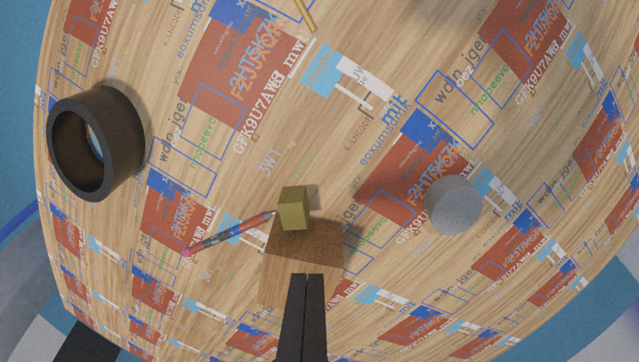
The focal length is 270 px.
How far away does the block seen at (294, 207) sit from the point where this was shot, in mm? 202 mm
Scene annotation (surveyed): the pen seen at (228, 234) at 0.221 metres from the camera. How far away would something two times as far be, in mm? 442 mm
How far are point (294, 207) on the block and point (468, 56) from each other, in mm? 158 mm
